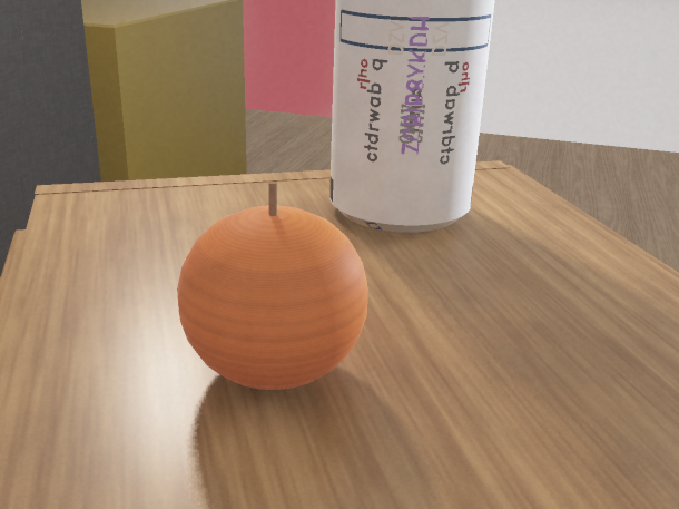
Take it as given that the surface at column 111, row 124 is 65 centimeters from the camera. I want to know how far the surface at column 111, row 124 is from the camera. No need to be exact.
65 centimeters
